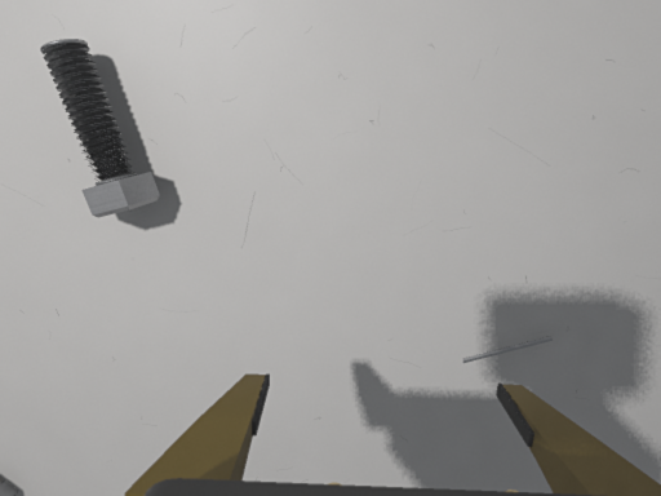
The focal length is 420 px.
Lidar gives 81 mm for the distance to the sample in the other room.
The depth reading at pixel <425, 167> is 219 mm.
